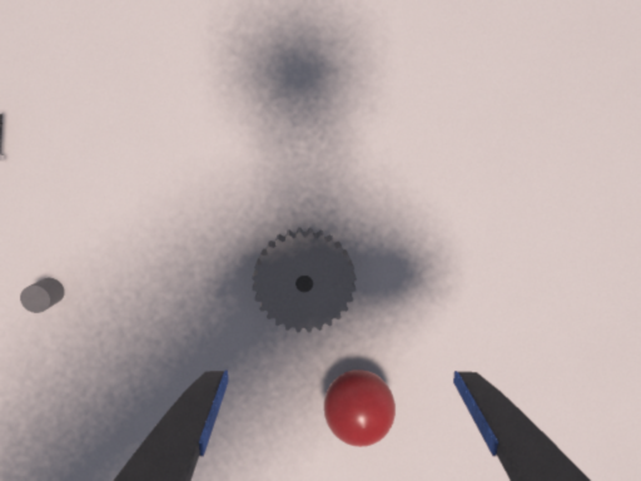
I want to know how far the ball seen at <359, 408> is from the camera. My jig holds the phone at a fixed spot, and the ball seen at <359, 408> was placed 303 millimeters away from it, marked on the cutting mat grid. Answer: 303 millimeters
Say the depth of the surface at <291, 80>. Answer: 305 millimeters
